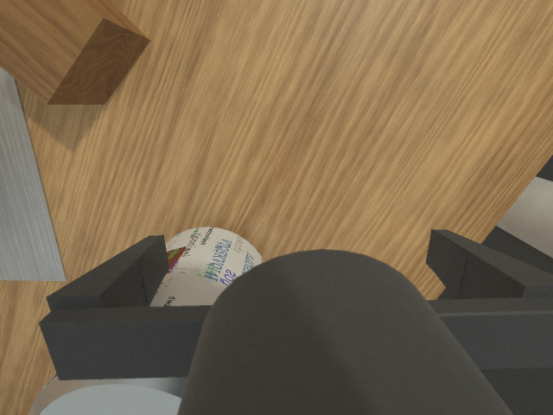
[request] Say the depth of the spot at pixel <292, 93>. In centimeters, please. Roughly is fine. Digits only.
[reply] 16
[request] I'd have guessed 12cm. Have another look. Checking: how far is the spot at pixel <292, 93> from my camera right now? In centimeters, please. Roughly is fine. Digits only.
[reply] 16
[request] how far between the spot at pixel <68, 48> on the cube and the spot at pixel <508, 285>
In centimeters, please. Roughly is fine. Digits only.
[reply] 17
